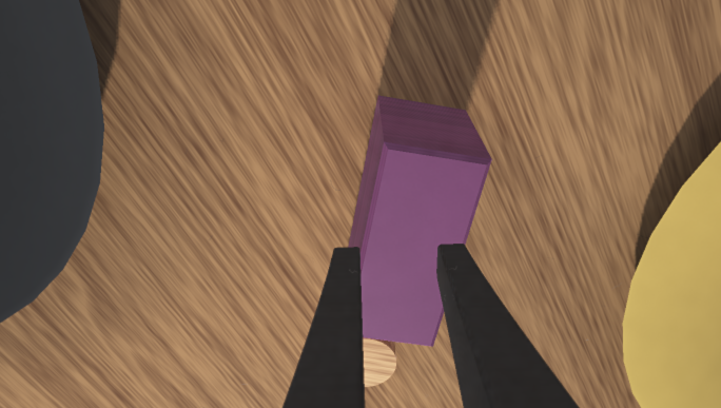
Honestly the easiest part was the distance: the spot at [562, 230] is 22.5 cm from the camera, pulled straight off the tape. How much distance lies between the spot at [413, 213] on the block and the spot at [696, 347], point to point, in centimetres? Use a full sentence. The segment joining the spot at [413, 213] on the block and the spot at [696, 347] has a length of 15.9 cm.
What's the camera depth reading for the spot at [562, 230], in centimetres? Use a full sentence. The spot at [562, 230] has a depth from the camera of 22.5 cm.
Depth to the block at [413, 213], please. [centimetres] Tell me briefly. The block at [413, 213] sits 16.8 cm from the camera.
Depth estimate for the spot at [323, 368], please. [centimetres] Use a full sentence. The camera is separated from the spot at [323, 368] by 10.4 cm.
